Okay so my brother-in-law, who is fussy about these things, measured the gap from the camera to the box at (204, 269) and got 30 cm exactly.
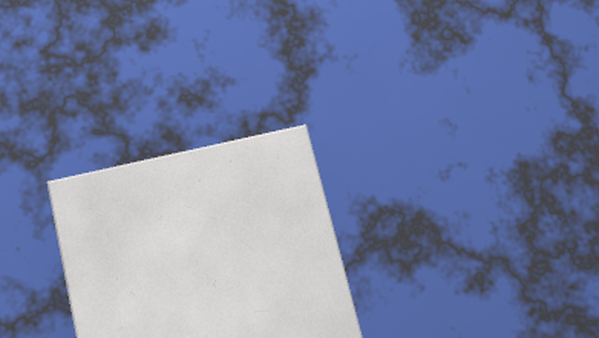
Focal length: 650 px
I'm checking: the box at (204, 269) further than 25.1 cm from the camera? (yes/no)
yes
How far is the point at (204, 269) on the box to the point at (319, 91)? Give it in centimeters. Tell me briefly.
17.4 cm
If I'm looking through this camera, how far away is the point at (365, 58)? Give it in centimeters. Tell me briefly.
Depth: 44.2 cm.
